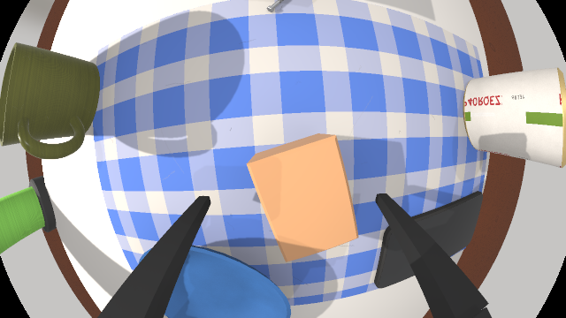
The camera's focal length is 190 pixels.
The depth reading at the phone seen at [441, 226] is 0.12m.
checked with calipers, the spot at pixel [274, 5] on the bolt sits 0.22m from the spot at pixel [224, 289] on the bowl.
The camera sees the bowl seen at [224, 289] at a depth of 0.13m.
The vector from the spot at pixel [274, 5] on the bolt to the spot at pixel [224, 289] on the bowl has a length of 0.22m.
